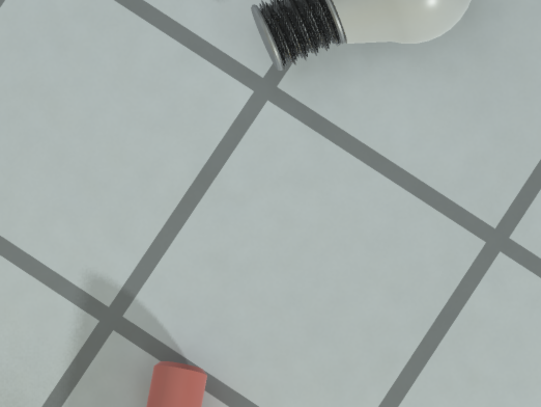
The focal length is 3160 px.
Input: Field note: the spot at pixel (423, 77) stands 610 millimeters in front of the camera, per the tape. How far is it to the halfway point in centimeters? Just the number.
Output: 30.5
